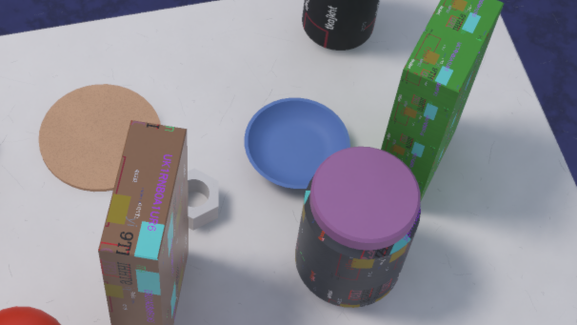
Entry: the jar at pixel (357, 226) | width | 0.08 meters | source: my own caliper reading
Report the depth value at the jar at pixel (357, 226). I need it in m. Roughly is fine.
around 0.76 meters
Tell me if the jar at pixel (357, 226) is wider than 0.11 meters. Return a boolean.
false
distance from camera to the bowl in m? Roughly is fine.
around 0.92 meters
